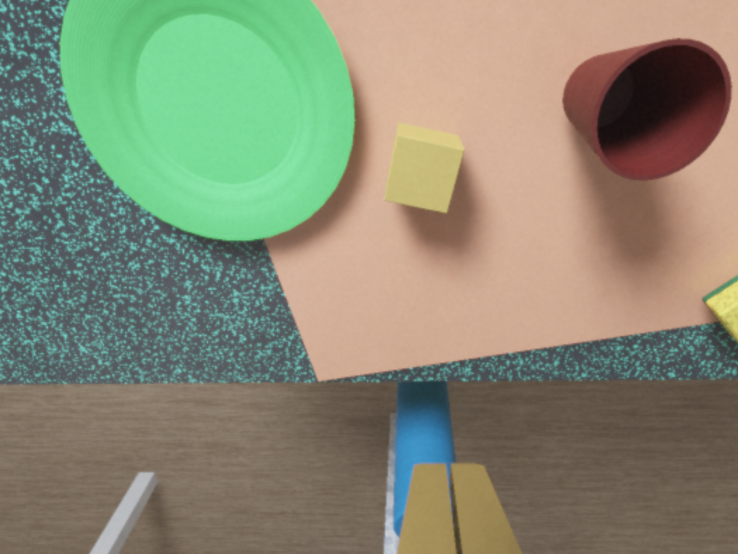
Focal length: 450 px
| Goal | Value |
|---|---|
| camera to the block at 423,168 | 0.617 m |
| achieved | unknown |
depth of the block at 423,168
0.314 m

